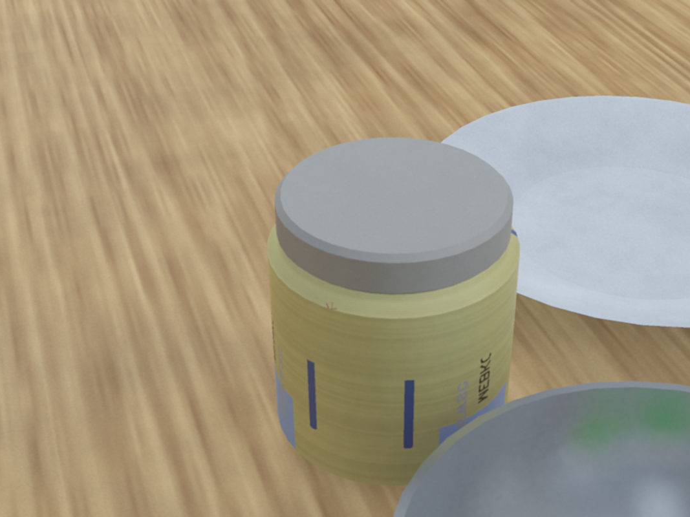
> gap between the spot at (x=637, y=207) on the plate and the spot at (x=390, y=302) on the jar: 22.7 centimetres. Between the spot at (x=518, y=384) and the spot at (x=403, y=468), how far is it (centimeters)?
7.6
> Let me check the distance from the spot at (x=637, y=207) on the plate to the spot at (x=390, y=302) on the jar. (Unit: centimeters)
22.7
